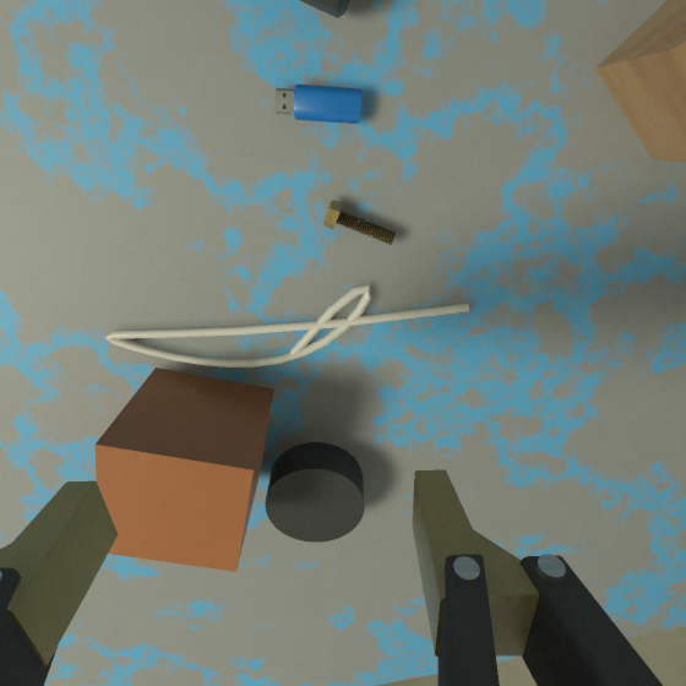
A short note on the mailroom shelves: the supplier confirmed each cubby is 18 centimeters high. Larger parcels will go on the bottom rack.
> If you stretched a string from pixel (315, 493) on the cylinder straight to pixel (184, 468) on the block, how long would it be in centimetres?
7.7 cm.
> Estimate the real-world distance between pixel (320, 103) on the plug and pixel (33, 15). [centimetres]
10.3 cm.
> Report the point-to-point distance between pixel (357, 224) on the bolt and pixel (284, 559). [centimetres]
20.8 cm.
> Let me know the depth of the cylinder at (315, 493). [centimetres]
21.9 cm.
